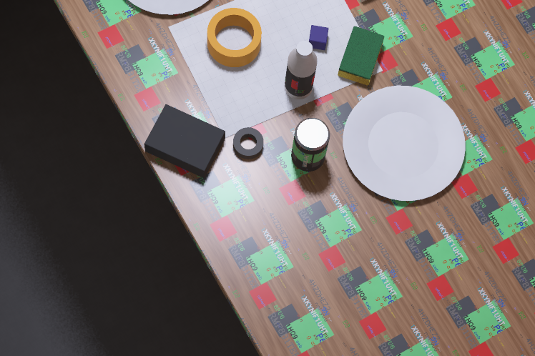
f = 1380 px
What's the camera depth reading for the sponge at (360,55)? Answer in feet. approximately 9 ft
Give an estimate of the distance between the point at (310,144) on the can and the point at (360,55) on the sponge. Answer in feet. approximately 0.9 ft
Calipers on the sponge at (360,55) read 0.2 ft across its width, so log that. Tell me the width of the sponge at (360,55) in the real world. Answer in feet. 0.2 ft
